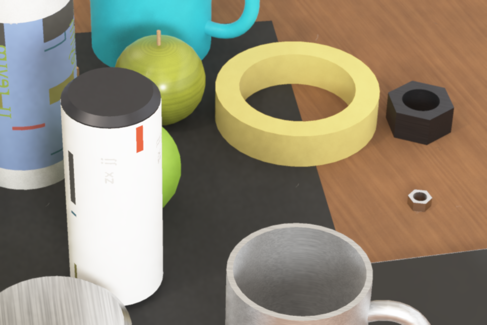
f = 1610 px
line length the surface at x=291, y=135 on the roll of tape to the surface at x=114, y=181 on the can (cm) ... 18.4
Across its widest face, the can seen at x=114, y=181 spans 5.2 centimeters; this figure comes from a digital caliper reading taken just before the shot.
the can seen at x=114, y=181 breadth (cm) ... 5.2
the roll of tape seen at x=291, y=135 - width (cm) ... 10.4
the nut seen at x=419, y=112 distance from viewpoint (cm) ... 102.9
